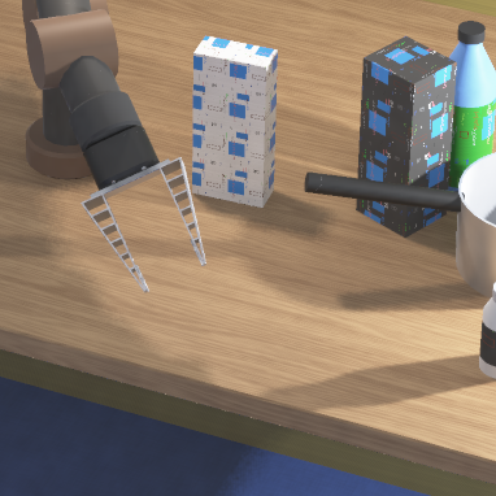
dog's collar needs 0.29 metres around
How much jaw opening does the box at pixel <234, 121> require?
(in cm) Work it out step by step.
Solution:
Distance: about 317.7 cm
Edges: (193, 120), (275, 123)
Apparent span = sqrt((275 - 193)^2 + (123 - 120)^2) = 82 px
Focal length: about 2880 px
Actual span = distance * apparent span / focal length = 317.7 * 82 / 2880 = 9.0 cm
